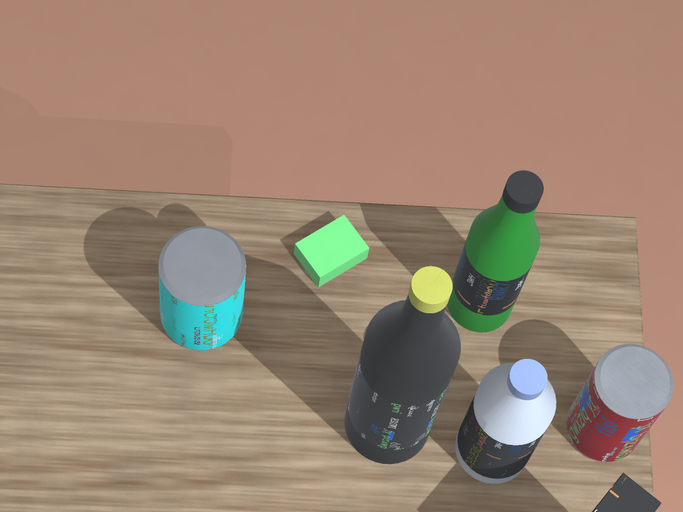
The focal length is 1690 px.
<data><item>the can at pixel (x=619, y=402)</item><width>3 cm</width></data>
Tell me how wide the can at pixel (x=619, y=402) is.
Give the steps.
Physical size = 3.0 cm (from the question)
No estimate is needed, so the answer is 3.0 cm.
